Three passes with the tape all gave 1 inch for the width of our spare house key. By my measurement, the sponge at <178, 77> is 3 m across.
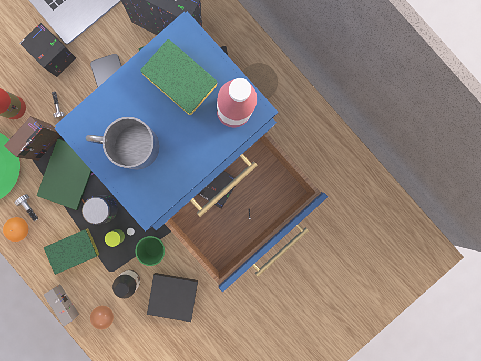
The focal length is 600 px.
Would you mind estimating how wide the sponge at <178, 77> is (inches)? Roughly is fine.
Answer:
Roughly 3 inches. The 3 m figure must have the wrong number or unit.
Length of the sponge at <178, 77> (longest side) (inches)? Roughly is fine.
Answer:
5 inches.
